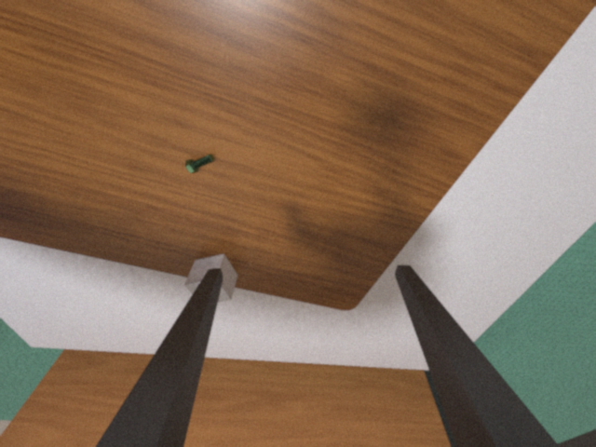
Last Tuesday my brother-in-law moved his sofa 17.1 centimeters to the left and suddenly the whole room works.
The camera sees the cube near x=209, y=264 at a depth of 32.3 centimeters.
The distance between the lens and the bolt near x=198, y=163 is 24.5 centimeters.
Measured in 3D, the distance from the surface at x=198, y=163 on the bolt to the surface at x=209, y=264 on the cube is 13.4 centimeters.
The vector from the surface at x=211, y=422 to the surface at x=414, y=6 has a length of 67.4 centimeters.
